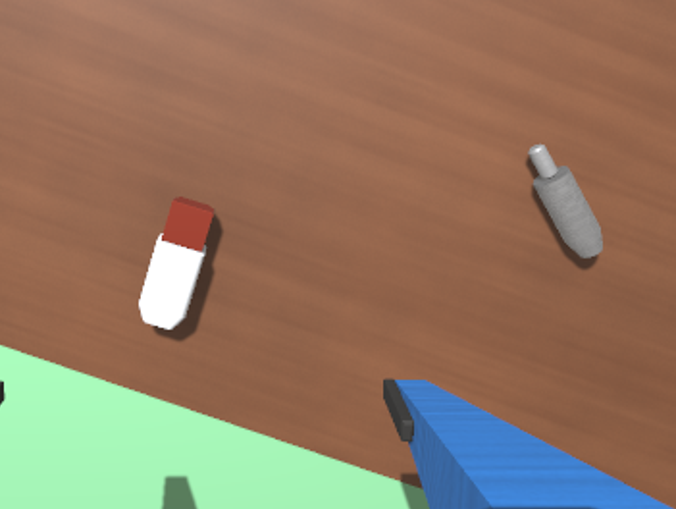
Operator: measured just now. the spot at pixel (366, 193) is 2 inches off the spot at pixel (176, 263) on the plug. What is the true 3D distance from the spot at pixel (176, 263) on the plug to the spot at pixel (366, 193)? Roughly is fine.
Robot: 2 inches
